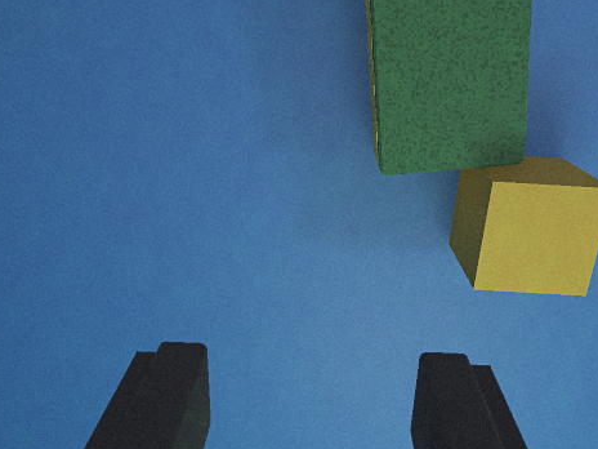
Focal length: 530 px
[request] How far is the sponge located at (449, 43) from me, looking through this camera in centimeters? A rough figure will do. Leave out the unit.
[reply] 21
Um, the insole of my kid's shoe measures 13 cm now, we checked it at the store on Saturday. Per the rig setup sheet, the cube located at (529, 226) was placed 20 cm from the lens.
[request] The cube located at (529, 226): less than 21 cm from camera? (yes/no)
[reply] yes
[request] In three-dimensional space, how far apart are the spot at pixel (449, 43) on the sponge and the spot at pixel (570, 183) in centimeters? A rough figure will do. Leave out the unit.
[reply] 7
